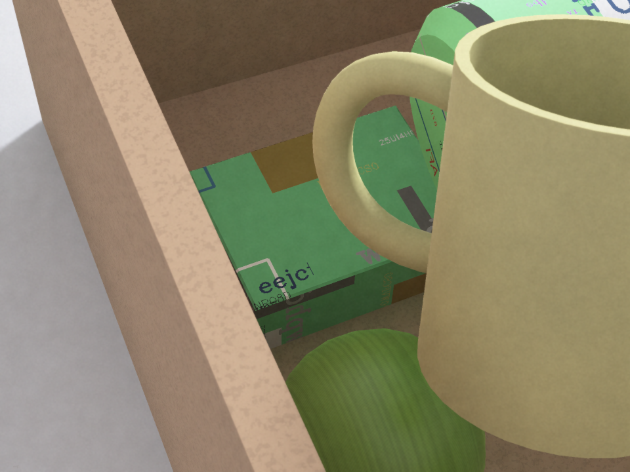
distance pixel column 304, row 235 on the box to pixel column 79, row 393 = 9.5 centimeters.
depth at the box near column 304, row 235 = 40 centimeters.
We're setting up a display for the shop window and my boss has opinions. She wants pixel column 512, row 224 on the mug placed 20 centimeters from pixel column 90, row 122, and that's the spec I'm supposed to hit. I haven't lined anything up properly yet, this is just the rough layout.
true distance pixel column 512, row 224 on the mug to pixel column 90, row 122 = 11.1 centimeters.
